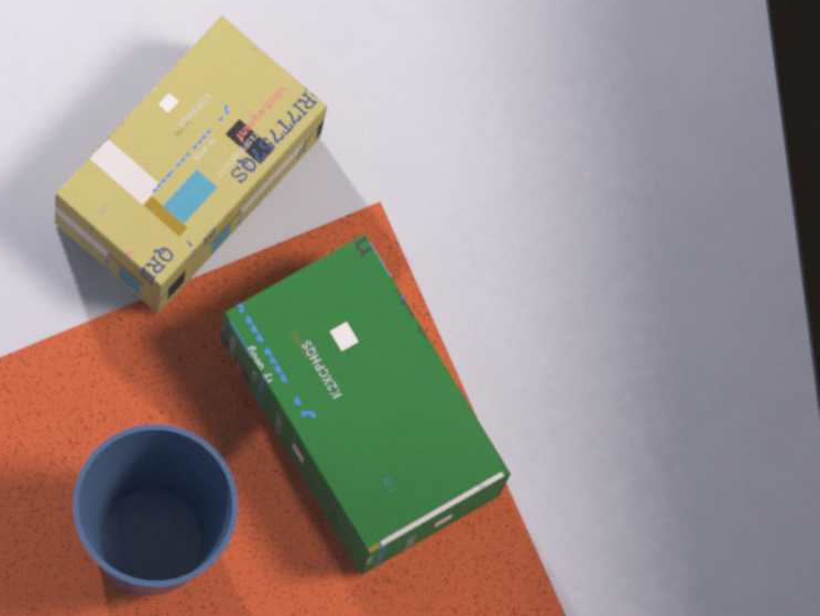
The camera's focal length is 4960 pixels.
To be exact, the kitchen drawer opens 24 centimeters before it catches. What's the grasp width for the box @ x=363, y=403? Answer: 10 centimeters
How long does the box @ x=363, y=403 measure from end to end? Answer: 16 centimeters
